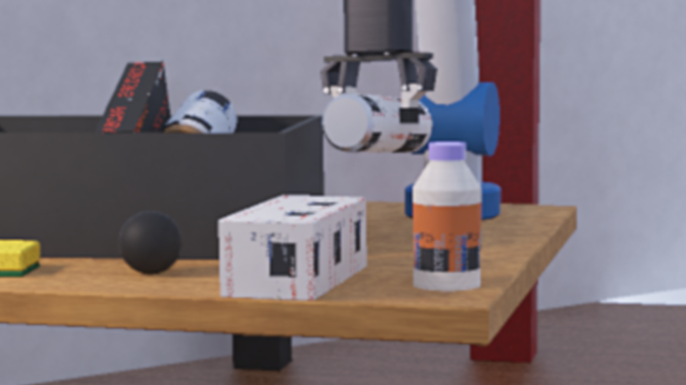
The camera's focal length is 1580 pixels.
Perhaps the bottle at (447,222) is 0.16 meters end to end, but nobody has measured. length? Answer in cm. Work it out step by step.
Depth ≈ 130.5 cm
Opposite edges: (446, 143), (446, 289)
Apparent size = 289 - 143 = 146 px
Real size = depth × apparent size / focal length = 130.5 × 146 / 1580 = 12.1 cm
